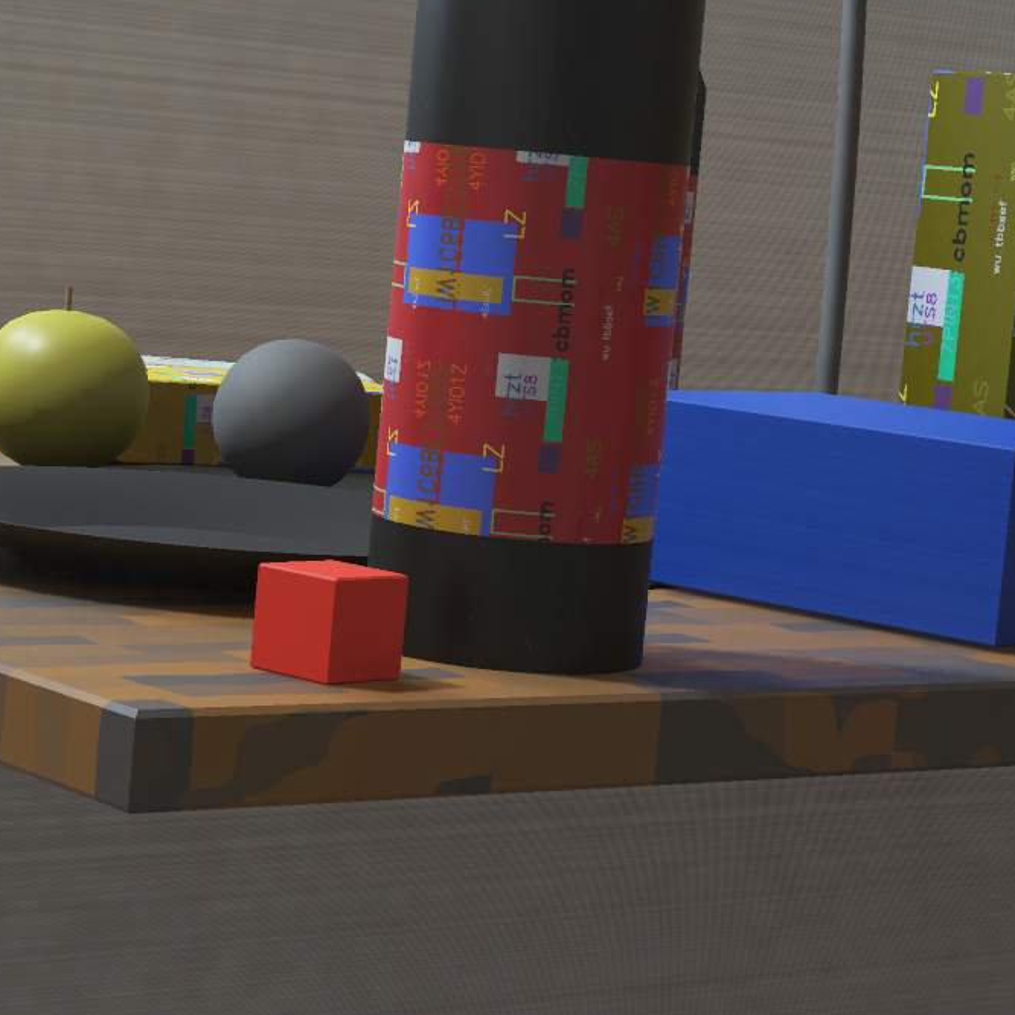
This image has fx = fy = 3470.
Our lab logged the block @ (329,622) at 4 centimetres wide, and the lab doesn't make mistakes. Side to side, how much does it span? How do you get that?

True size = 4.0 cm (given)
So the width is 4.0 cm.
